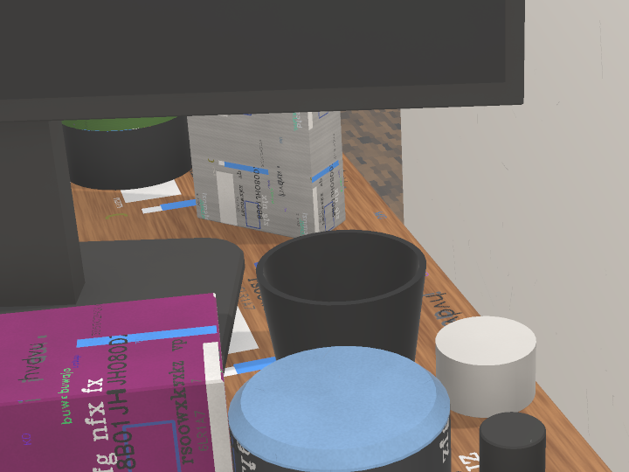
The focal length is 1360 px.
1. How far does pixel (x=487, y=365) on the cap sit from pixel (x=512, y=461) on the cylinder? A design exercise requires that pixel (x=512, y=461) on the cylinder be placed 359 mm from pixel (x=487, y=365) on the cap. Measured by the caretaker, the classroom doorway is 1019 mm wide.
Approx. 70 mm
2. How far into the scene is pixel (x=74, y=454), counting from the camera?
Approx. 458 mm
